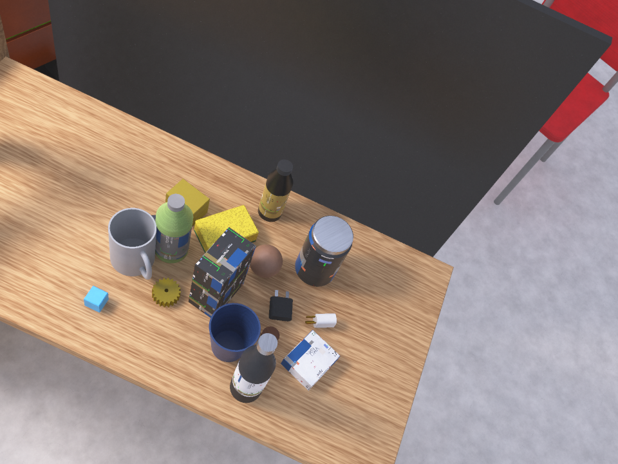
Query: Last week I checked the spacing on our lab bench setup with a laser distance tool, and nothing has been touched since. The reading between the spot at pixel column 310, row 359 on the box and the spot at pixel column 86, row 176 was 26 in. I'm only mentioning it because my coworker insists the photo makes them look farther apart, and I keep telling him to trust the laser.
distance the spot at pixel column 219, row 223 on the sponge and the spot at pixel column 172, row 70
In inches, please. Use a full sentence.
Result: The direct distance between the spot at pixel column 219, row 223 on the sponge and the spot at pixel column 172, row 70 works out to 21.2 in.
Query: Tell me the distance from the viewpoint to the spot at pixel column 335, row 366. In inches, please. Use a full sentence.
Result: The spot at pixel column 335, row 366 has a depth from the camera of 54.9 in.
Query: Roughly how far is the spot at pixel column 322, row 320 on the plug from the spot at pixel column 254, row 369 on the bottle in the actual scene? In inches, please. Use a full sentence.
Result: Going straight from the spot at pixel column 322, row 320 on the plug to the spot at pixel column 254, row 369 on the bottle covers 10.9 in.
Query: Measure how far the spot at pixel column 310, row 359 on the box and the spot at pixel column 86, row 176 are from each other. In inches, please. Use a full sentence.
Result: From the spot at pixel column 310, row 359 on the box to the spot at pixel column 86, row 176 it is 26 in.
